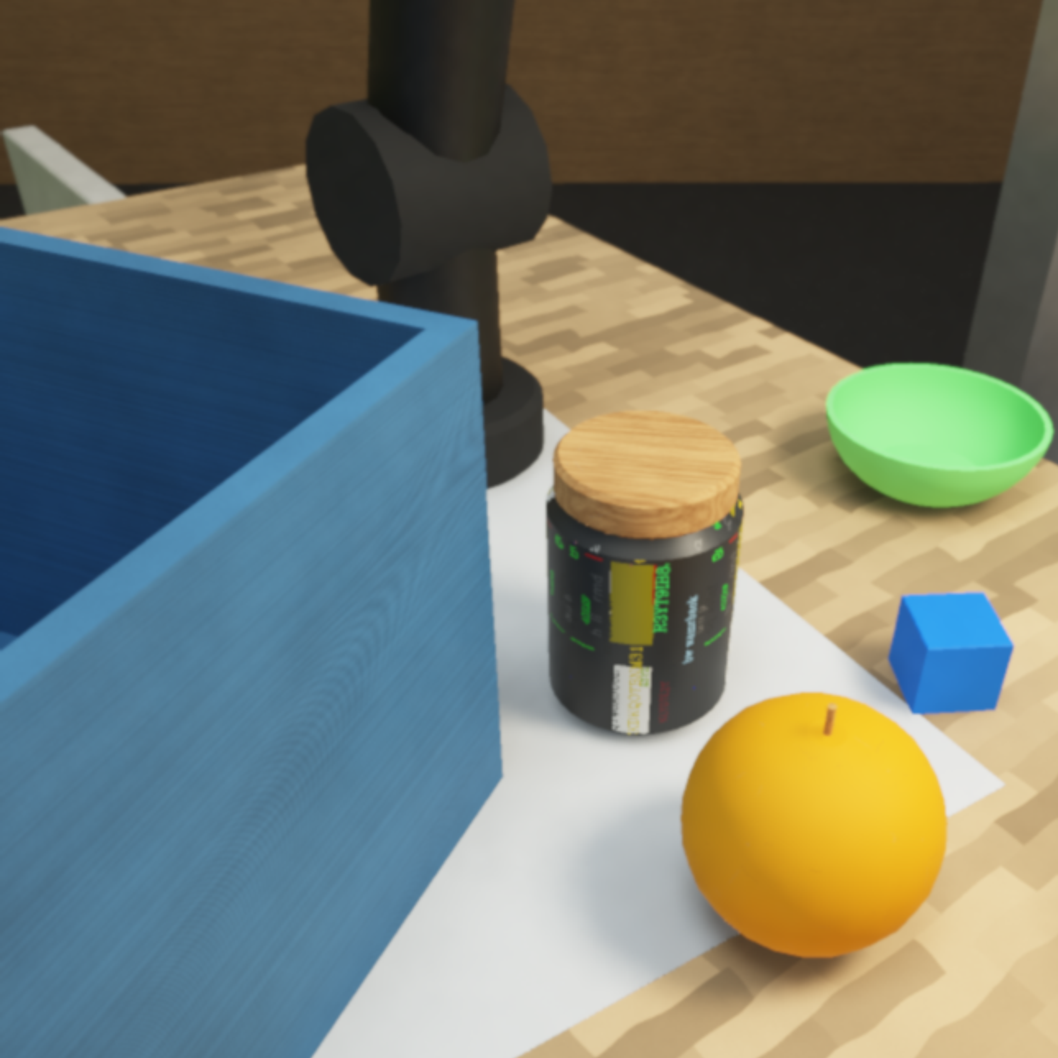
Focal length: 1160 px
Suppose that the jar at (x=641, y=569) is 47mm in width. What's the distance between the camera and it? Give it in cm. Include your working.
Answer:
Actual size: about 4.7 cm (your figure)
Edge pixels: (547, 572), (736, 572)
Apparent size = 736 - 547 = 189 px
Distance = focal length * actual size / apparent size = 1160 * 4.7 / 189 = 28.8 cm
